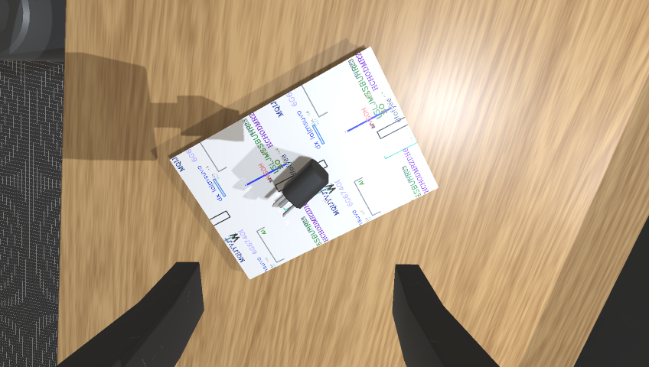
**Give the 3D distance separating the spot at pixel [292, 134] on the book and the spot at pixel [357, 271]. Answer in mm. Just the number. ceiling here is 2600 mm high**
158

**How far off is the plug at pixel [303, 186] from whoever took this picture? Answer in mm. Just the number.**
328

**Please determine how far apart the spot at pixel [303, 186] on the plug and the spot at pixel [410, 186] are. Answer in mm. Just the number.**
103

